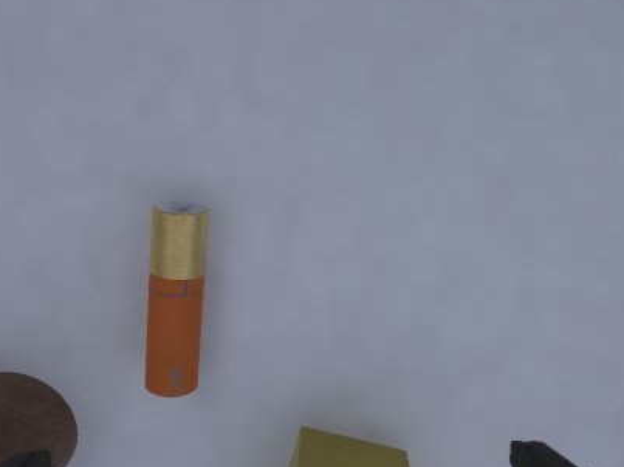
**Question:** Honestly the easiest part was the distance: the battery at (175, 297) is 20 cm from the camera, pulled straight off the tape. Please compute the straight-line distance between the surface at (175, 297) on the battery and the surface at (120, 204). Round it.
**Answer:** I get 4 cm.

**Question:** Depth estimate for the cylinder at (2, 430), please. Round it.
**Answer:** The camera is 20 cm from the cylinder at (2, 430).

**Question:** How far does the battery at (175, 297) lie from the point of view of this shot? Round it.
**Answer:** The stated value is 20 cm.

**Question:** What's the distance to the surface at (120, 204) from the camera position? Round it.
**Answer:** 21 cm.

